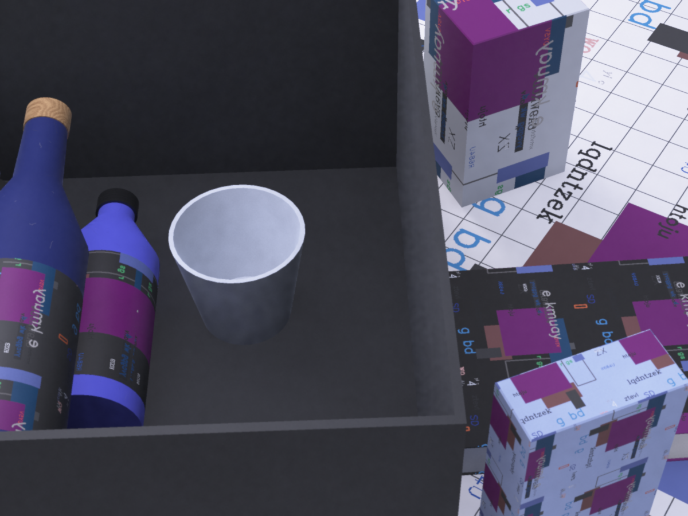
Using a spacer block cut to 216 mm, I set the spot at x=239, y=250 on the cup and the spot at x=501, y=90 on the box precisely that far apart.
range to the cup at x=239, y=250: 835 mm
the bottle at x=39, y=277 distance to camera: 677 mm
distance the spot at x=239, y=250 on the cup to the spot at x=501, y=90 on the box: 216 mm
